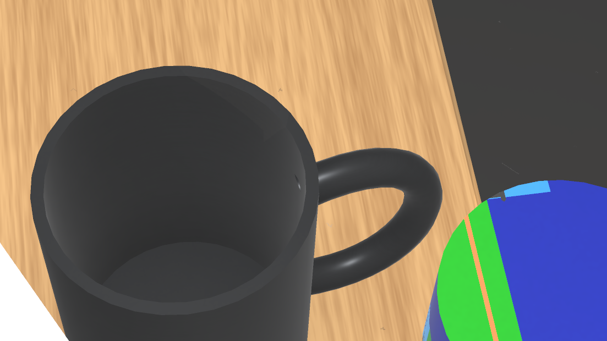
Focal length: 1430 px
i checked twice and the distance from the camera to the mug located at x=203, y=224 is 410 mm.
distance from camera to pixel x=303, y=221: 326 mm
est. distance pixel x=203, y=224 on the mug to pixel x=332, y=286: 44 mm
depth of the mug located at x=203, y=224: 410 mm
